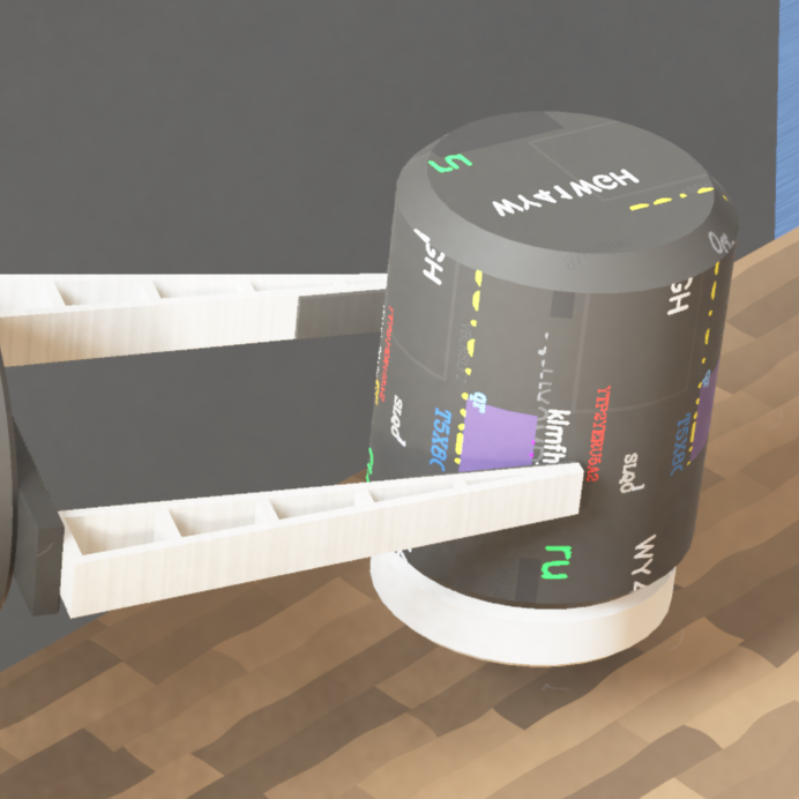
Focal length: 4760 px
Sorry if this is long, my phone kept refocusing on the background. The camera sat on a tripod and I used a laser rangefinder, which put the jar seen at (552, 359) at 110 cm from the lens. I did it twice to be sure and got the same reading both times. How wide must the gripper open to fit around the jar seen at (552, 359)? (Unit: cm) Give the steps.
Depth ≈ 110.0 cm (your figure)
Endpoints: (378, 371), (712, 406)
Apparent span = √((712 - 378)² + (406 - 371)²) = 336 px
Physical span = depth × apparent span / focal length = 110.0 × 336 / 4760 = 7.8 cm
